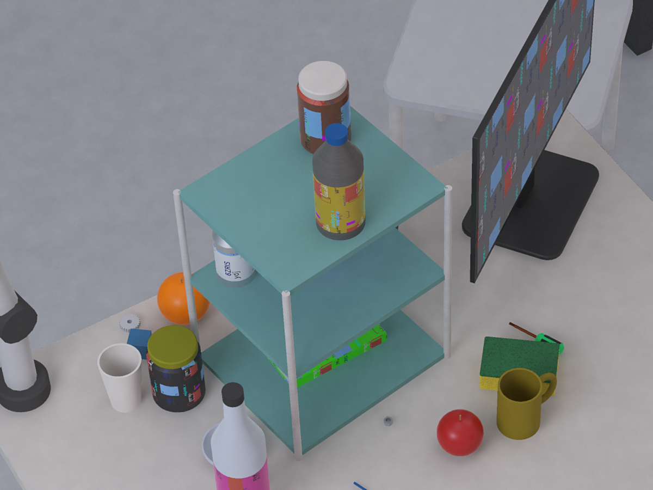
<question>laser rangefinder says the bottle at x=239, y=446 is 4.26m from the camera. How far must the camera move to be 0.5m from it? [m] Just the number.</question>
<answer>3.76</answer>
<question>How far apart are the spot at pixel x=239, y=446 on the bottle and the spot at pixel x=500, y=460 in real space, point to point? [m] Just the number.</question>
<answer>0.6</answer>
